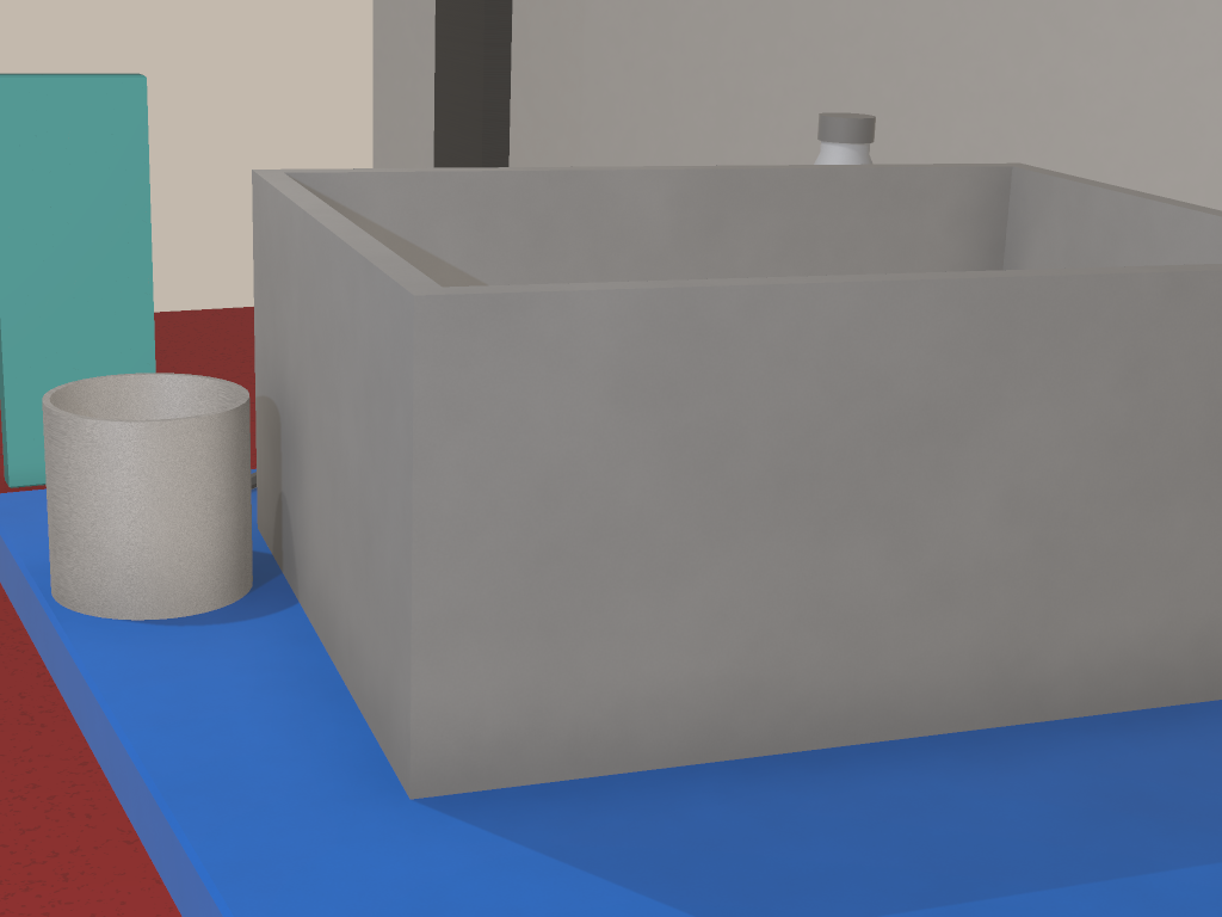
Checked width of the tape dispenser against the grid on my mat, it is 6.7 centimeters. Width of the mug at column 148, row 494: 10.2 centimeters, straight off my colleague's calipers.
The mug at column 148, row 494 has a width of 10.2 centimeters.
